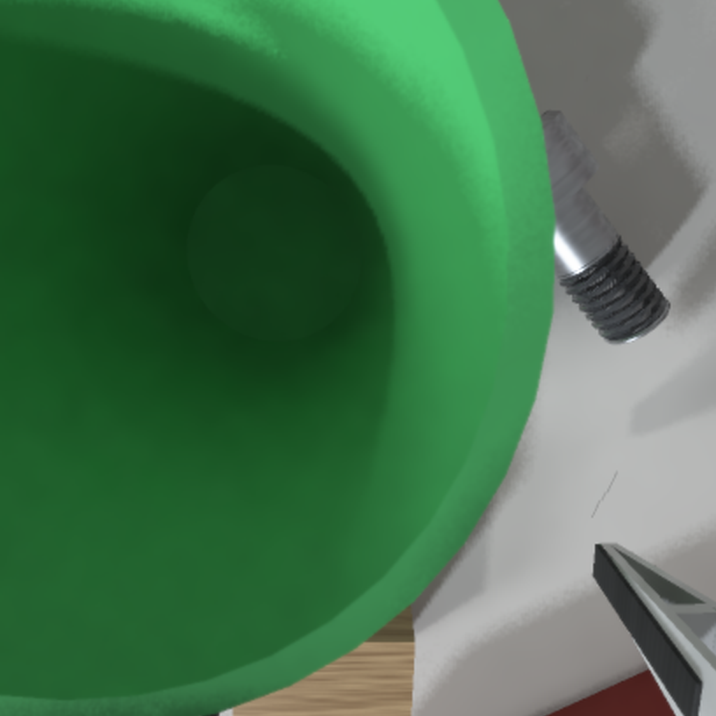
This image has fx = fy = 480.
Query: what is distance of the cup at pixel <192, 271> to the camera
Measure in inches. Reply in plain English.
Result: Relative to the camera, the cup at pixel <192, 271> sits at a depth of 4.4 inches.
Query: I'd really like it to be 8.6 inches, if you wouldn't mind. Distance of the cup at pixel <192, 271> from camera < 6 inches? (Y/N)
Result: Y
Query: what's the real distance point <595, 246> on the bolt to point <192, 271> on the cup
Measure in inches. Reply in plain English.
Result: Straight-line distance, point <595, 246> on the bolt to point <192, 271> on the cup: 3.5 inches.
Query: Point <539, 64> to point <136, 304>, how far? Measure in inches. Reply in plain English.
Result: In the real scene, point <539, 64> and point <136, 304> are separated by 4 inches, point to point.
